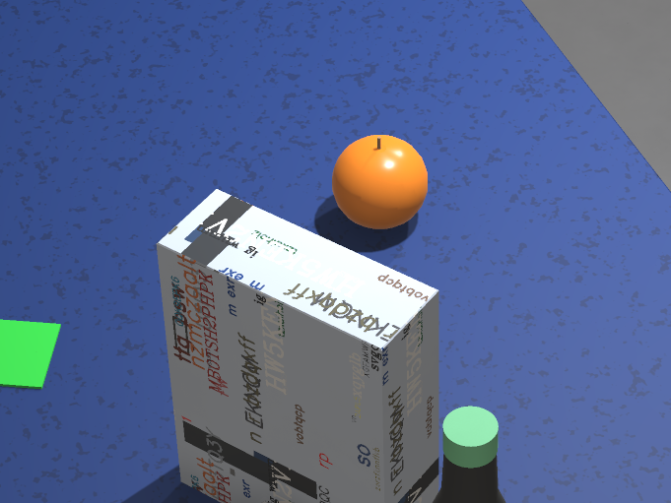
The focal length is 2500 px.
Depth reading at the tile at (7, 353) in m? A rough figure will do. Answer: Around 1.7 meters.
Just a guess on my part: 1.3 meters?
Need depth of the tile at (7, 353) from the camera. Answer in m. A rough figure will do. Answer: Around 1.7 meters.
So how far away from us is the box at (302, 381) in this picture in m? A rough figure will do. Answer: Around 1.5 meters.
